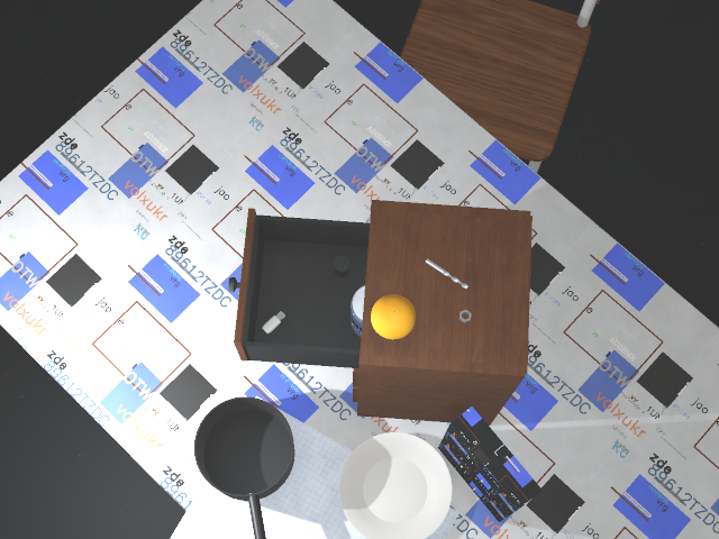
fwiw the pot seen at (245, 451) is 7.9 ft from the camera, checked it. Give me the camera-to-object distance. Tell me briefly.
Relative to the camera, the pot seen at (245, 451) sits at a depth of 7.9 ft.
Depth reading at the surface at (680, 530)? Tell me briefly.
The depth of the surface at (680, 530) is 7.8 ft.
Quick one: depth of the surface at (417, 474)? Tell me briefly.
The surface at (417, 474) sits 7.9 ft from the camera.
